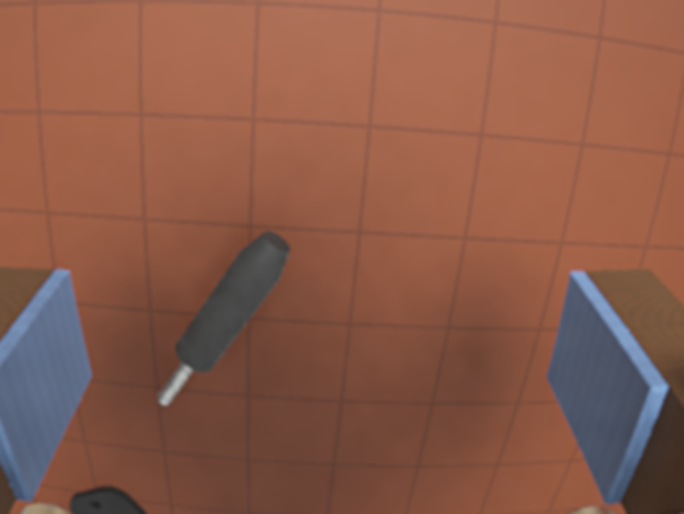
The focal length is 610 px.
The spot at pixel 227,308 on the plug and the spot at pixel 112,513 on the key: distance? About 0.097m
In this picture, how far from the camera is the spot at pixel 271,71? About 0.121m
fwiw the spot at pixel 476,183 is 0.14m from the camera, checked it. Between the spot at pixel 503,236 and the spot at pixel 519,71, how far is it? About 0.041m
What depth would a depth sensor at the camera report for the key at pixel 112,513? About 0.185m
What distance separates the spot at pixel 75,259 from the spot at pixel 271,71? About 0.07m
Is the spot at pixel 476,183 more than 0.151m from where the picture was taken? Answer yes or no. No
